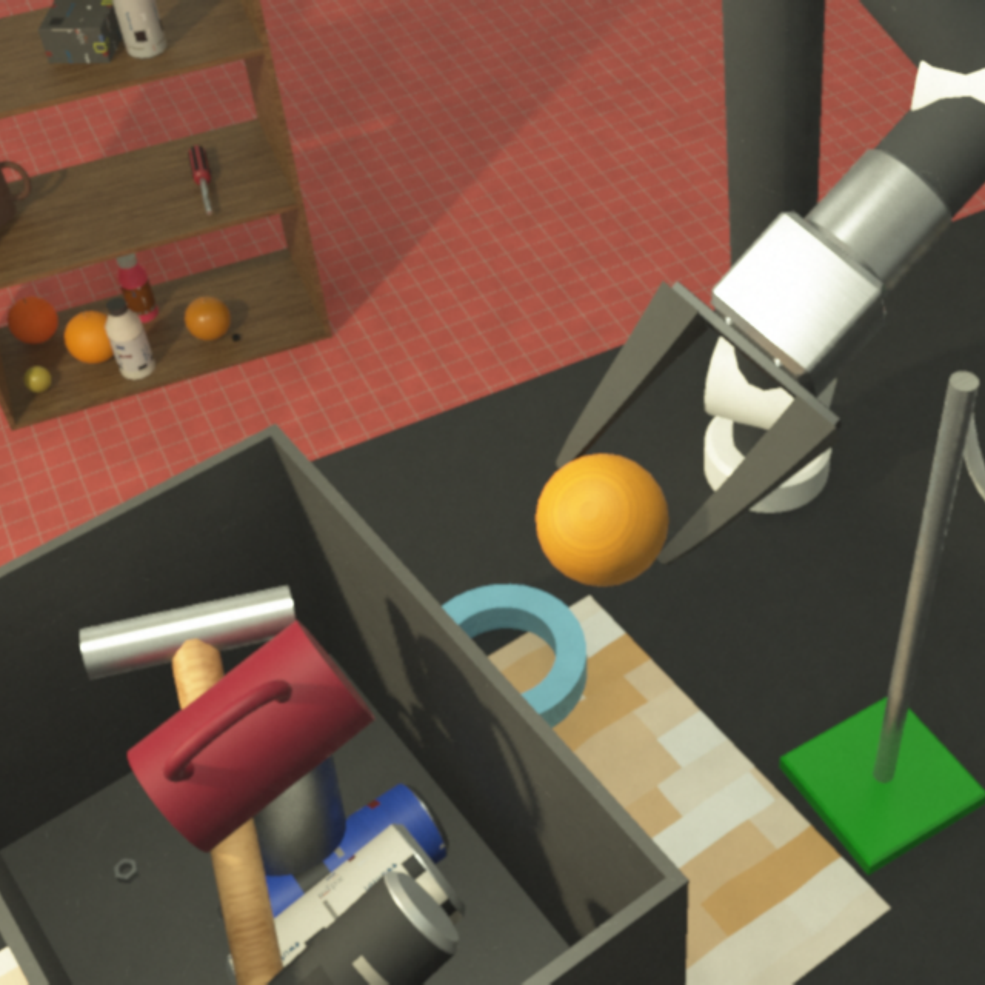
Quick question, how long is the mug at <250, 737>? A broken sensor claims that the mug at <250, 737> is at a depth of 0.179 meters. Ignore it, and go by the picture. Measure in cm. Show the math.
Distance from the camera ≈ 75.3 cm
Endpoints: (159, 809), (338, 668)
Span in the image = √((338 - 159)² + (809 - 668)²) = 228 px
Focal length ≈ 1500 px
Physical span = distance from the camera × span in the image / focal length = 75.3 × 228 / 1500 = 11.4 cm
